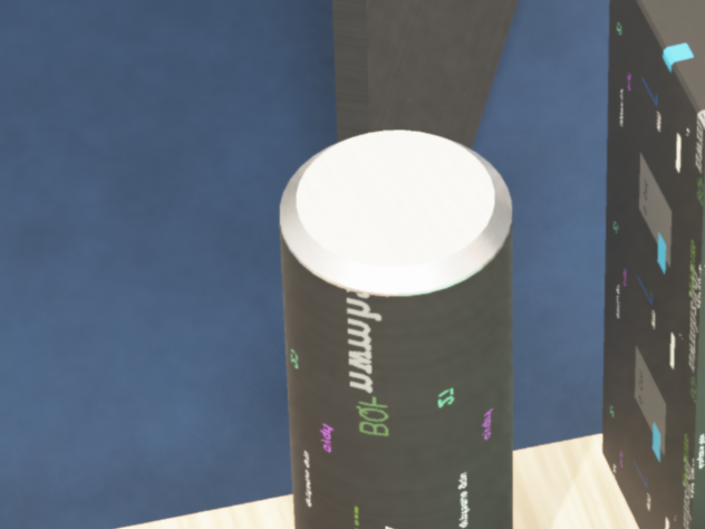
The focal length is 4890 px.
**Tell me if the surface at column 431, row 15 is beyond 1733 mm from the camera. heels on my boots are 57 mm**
Yes.

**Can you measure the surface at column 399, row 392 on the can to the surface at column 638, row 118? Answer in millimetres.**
~84 mm.

